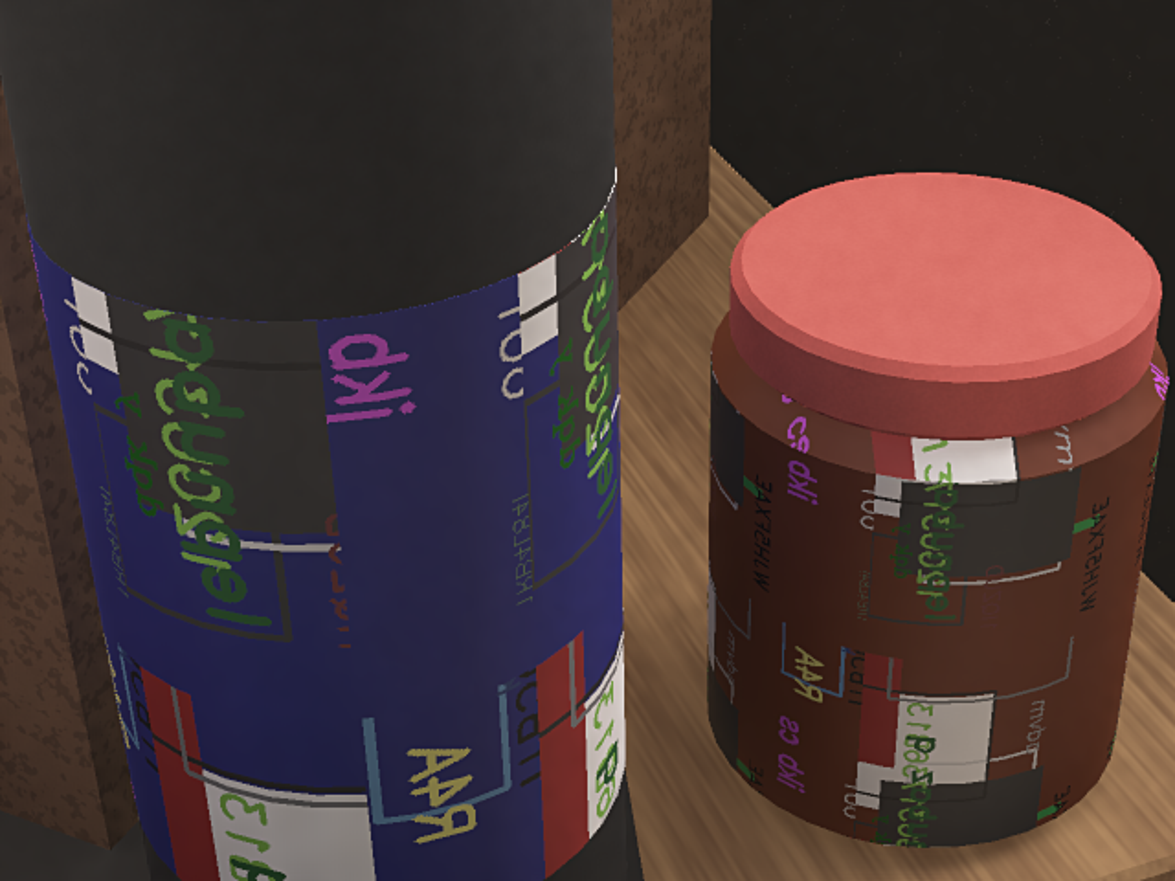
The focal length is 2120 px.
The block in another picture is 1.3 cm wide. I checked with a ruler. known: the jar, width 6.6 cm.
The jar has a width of 6.6 cm.
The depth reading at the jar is 29.6 cm.
